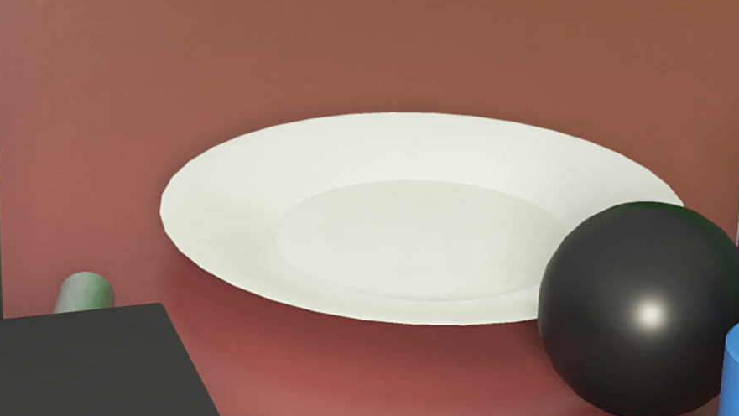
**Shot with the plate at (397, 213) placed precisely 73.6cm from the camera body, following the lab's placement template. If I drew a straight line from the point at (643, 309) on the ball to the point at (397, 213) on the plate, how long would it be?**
Roughly 16.1cm.

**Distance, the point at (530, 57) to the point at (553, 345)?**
Roughly 29.3cm.

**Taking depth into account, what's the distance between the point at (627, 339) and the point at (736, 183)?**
Roughly 19.9cm.

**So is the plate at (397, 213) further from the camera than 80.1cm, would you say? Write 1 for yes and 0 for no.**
0

